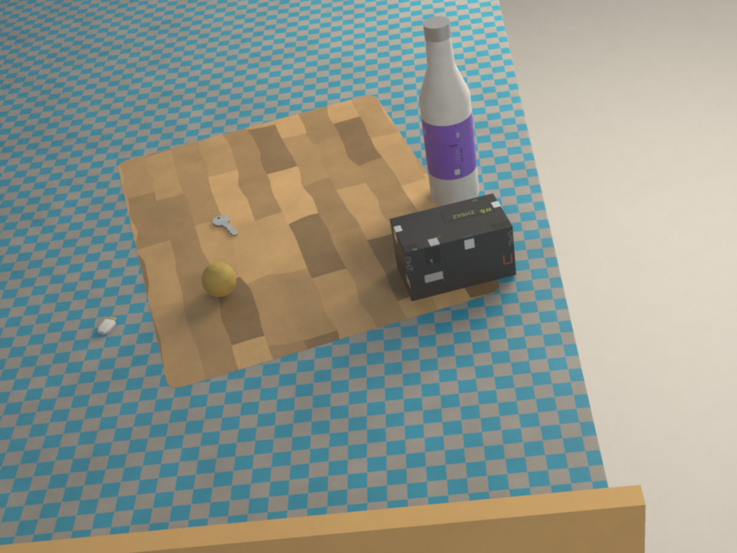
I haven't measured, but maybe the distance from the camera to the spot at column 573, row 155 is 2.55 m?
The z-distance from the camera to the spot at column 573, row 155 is 2.67 m.
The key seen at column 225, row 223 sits 1.41 m from the camera.
